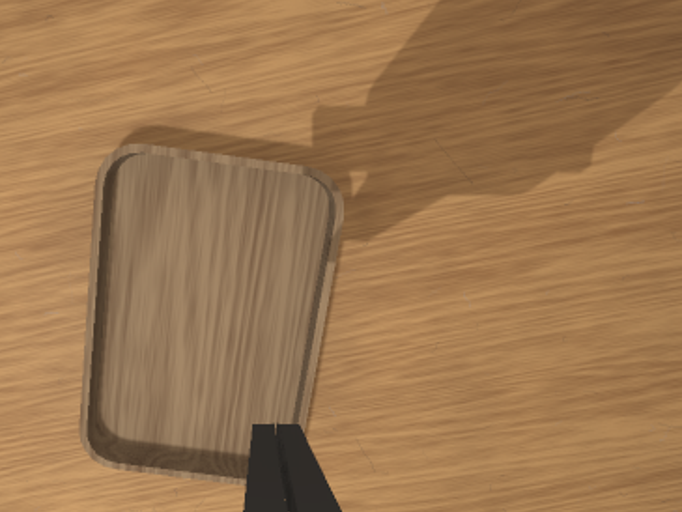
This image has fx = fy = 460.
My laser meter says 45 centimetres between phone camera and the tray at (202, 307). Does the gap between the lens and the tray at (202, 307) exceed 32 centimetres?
Yes
